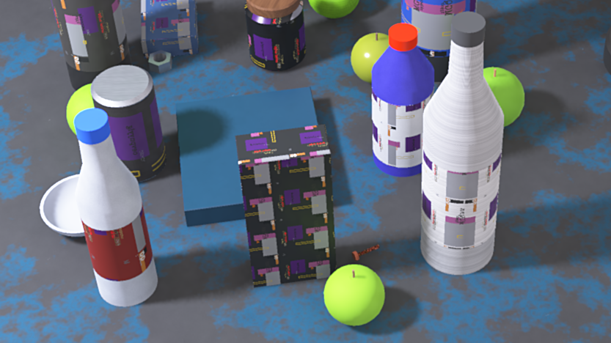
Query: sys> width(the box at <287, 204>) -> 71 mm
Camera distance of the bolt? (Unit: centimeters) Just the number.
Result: 107.7
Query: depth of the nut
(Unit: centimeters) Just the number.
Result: 127.7
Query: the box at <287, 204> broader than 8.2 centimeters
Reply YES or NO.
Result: NO
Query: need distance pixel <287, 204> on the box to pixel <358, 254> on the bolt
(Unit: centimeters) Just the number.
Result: 11
